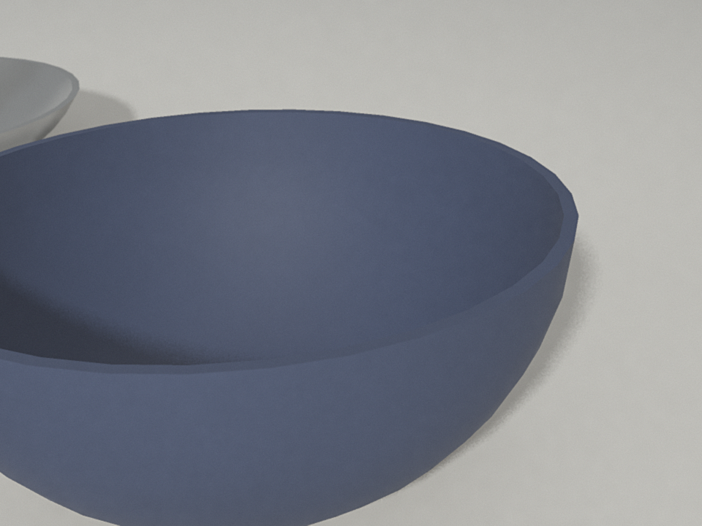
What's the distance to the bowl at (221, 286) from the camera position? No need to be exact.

31cm

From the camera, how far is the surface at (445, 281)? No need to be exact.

29cm

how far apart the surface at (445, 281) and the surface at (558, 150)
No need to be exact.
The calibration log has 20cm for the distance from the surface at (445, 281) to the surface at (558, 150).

20cm

